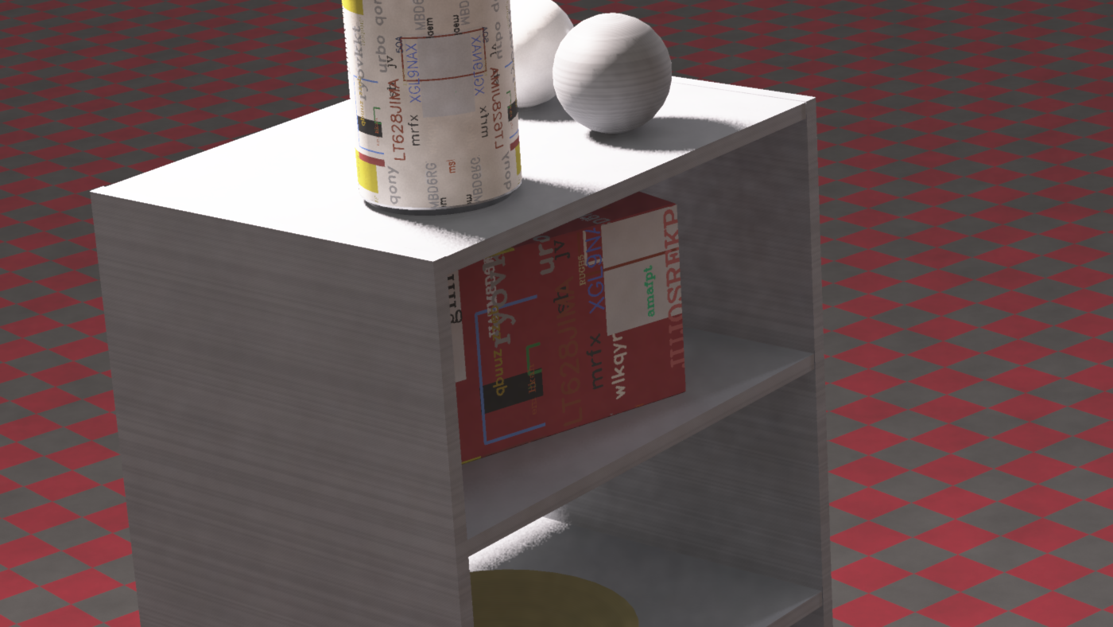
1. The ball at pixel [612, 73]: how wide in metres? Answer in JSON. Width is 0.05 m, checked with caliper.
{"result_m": 0.05}
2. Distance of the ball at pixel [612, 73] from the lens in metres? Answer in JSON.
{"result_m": 1.26}
